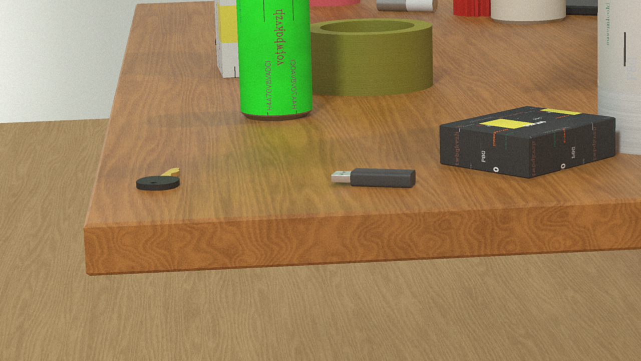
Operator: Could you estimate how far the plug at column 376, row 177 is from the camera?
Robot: 40.8 inches
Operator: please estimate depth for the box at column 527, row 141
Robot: 41.2 inches
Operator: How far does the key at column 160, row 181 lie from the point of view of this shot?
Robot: 41.6 inches
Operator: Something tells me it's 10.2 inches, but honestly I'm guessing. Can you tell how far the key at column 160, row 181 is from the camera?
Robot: 41.6 inches
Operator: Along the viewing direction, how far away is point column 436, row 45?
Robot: 64.4 inches
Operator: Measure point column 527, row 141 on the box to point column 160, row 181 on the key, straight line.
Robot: 8.7 inches
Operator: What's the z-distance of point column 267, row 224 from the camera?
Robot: 38.5 inches
